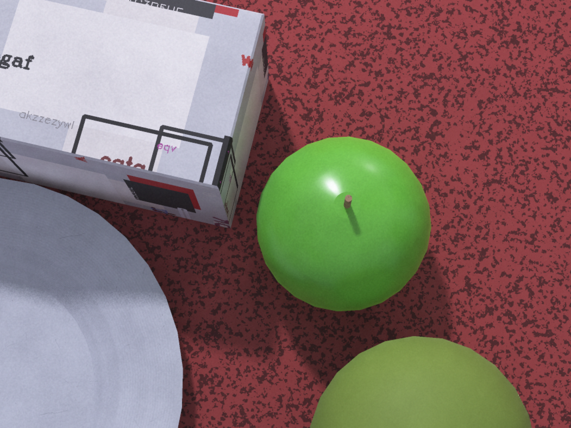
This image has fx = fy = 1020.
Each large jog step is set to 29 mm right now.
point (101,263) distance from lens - 410 mm
